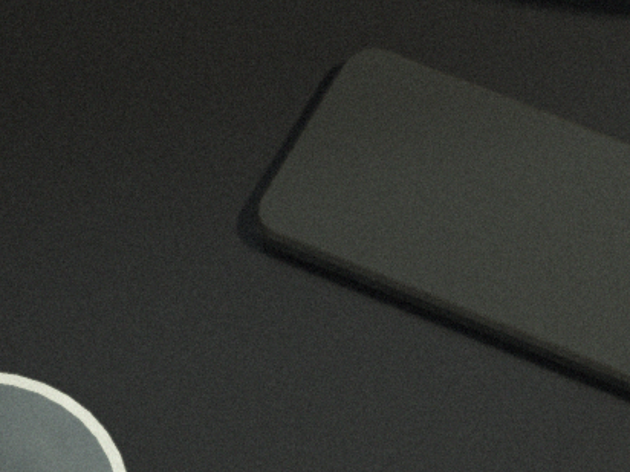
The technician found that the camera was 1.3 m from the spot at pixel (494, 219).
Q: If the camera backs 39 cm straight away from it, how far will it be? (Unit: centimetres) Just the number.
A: 169
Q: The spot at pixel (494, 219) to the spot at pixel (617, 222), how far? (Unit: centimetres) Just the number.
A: 4.4
